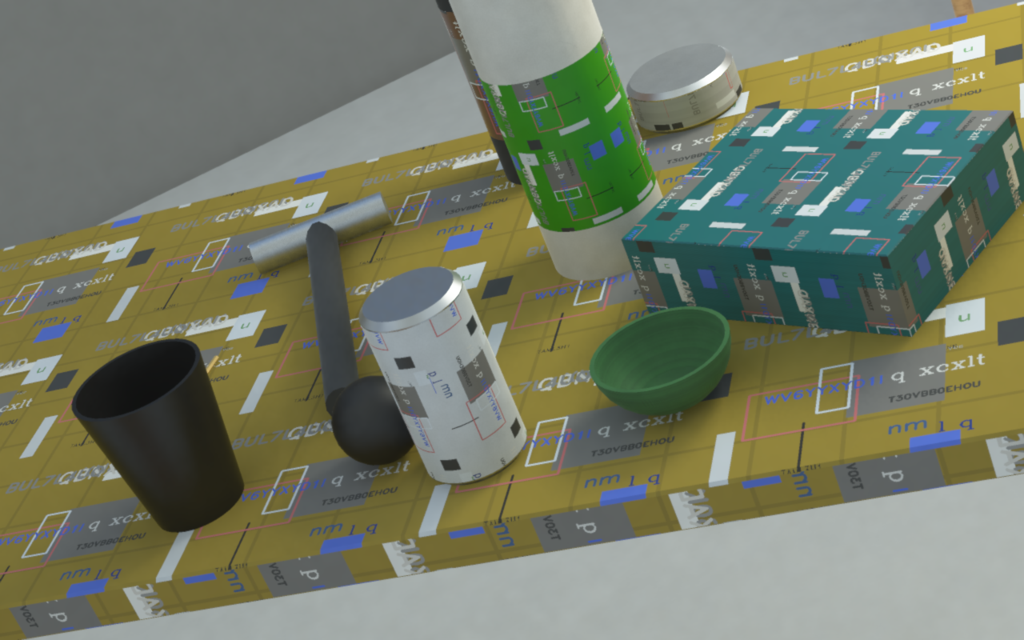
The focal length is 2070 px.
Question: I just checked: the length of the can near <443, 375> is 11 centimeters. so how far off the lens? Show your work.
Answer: True span: about 11.0 cm (as stated)
Edge pixels: (399, 274), (486, 478)
Apparent span = sqrt((486 - 399)^2 + (478 - 274)^2) = 222 px
Distance = focal length * true span / apparent span = 2070 * 11.0 / 222 = 102.6 cm
